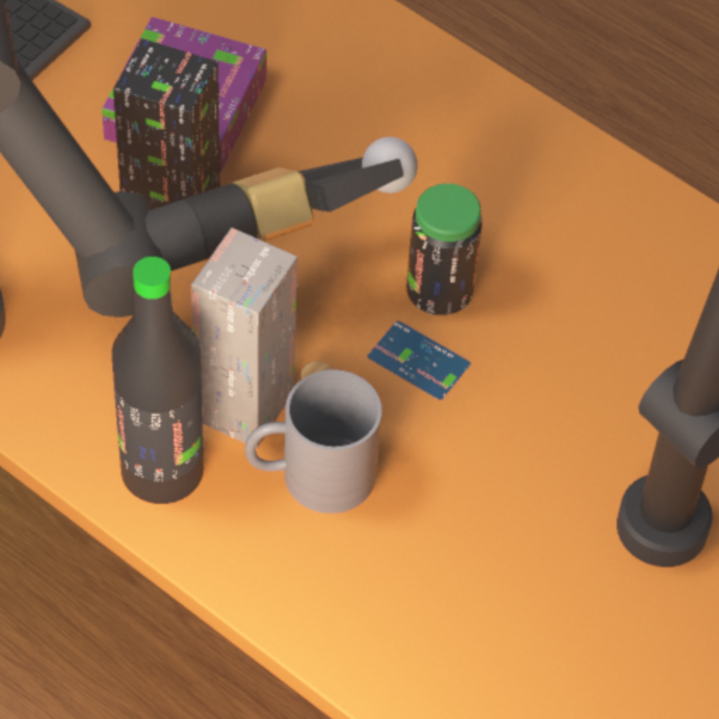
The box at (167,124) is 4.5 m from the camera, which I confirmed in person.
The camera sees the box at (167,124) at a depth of 4.5 m.
